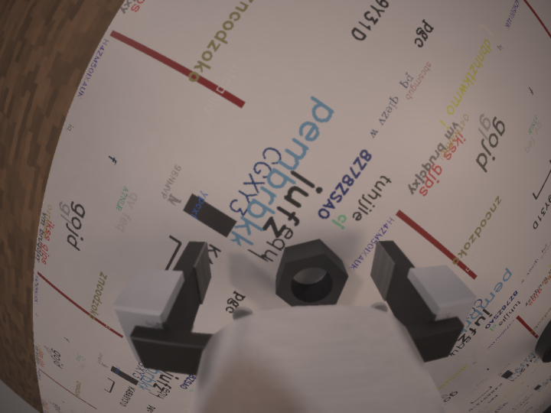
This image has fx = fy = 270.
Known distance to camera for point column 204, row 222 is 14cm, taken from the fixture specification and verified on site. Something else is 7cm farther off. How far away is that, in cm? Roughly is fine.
That would be 21cm.

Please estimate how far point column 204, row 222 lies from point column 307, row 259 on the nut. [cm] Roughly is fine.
6cm

